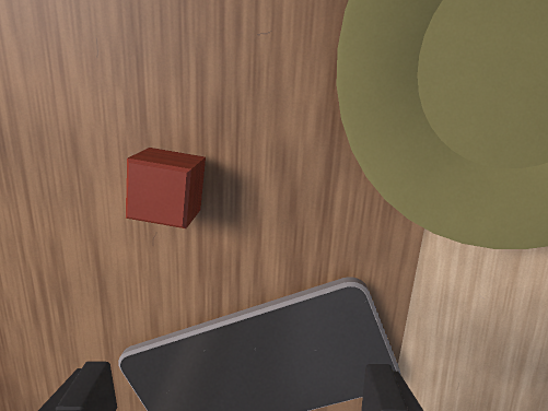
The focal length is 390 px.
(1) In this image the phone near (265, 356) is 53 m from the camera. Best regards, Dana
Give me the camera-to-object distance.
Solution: About 0.219 m, going by the photo. Is 53 m a typo?
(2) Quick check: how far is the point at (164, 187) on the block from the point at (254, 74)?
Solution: 0.065 m
